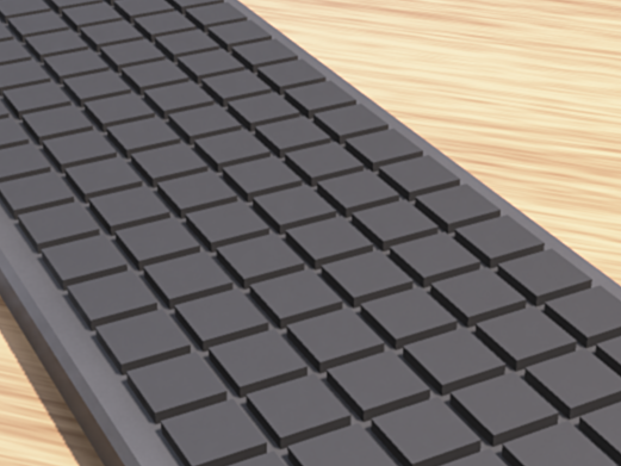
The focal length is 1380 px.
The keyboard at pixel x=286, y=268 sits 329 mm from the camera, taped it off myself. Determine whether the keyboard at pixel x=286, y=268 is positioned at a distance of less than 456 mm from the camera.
yes
